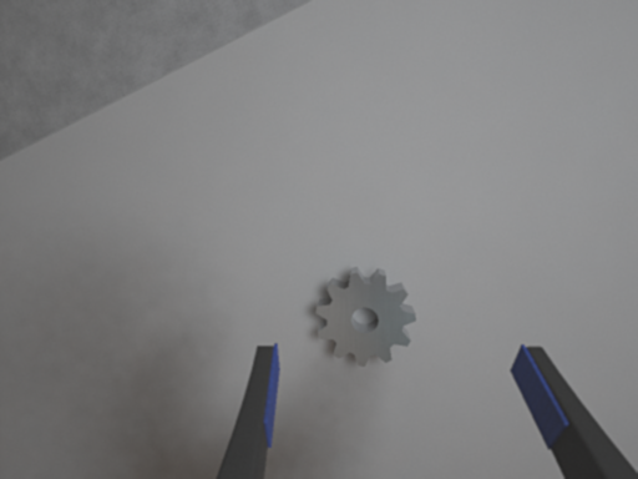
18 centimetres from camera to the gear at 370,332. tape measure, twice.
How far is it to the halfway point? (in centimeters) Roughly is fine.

9 centimetres.

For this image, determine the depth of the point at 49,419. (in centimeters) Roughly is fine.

22 centimetres.

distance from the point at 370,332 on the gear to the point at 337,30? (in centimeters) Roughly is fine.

14 centimetres.

